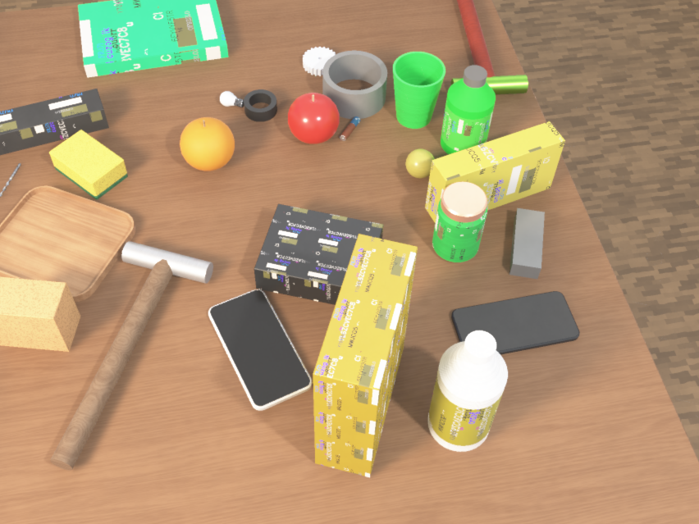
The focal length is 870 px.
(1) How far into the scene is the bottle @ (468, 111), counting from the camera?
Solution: The bottle @ (468, 111) sits about 1136 millimeters away.
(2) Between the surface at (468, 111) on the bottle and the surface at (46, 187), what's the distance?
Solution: Estimated: 566 millimeters.
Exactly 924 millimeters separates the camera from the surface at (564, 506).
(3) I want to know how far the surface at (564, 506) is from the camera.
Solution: The depth is 924 millimeters.
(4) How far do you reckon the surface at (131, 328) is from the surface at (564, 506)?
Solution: I get 524 millimeters.
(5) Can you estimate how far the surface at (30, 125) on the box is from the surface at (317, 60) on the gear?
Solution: I get 424 millimeters.
